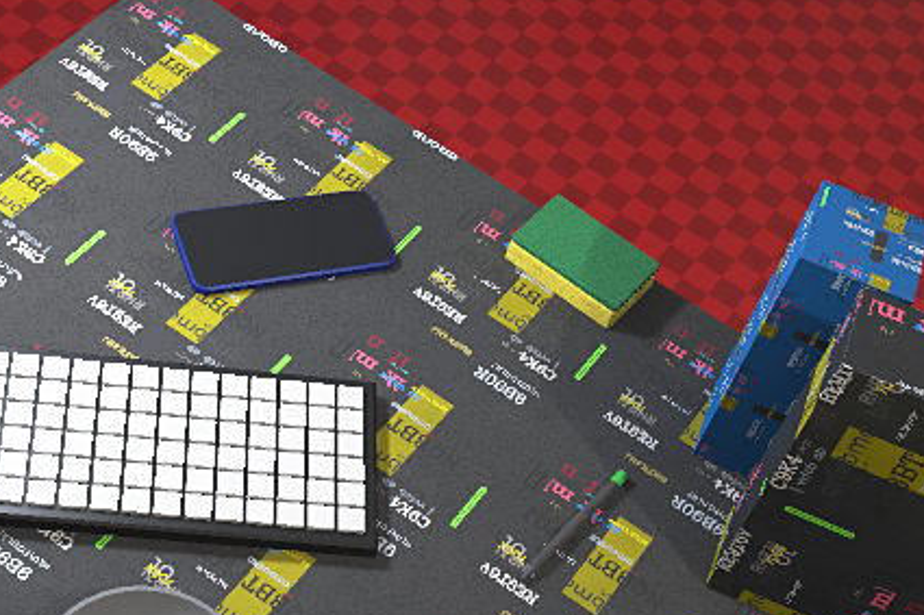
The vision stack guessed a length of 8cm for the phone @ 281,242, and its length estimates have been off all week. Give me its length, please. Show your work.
Distance ≈ 131.2 cm
Endpoints: (181, 255), (383, 226)
Span in the image = √((383 - 181)² + (255 - 226)²) = 204 px
Focal length ≈ 1890 px
Actual span = distance · span in the image / focal length = 131.2 · 204 / 1890 = 14.2 cm
